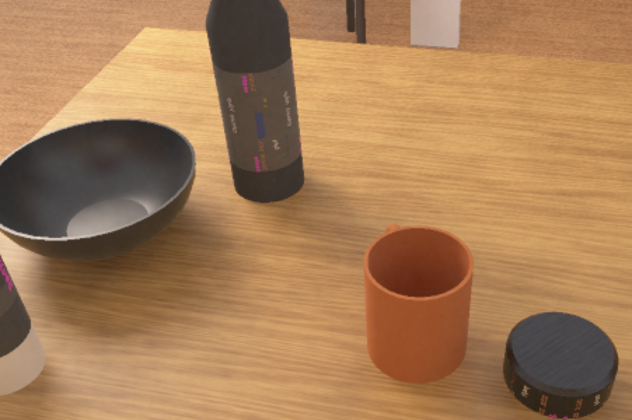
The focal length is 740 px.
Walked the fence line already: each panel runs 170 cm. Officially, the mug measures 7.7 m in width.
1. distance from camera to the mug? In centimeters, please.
54.6 cm.
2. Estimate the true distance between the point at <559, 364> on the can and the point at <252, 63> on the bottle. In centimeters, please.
37.3 cm.
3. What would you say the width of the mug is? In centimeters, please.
Roughly 7.7 cm. The 7.7 m figure must have the wrong number or unit.
